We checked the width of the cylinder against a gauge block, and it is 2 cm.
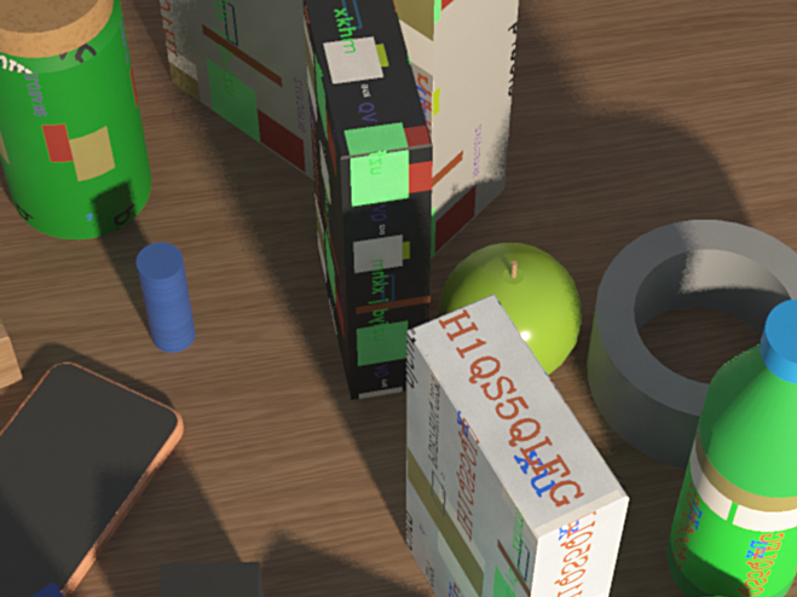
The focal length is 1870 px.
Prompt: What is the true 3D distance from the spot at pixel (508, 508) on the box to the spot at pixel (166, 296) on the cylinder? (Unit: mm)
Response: 255mm.

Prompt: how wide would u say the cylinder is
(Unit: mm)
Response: 20mm.

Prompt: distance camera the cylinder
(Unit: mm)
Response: 847mm.

